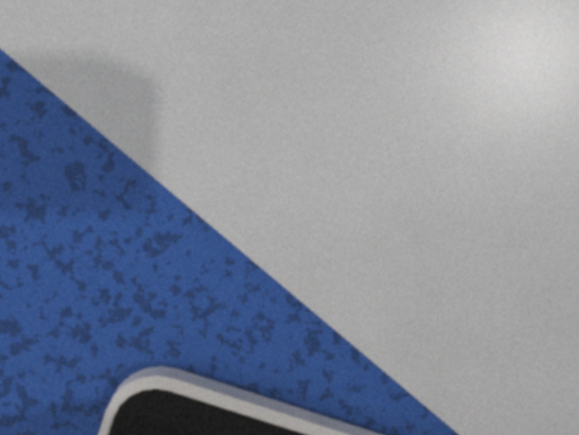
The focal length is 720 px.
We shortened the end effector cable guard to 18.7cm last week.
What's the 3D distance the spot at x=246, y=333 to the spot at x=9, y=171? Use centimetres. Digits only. 5.6
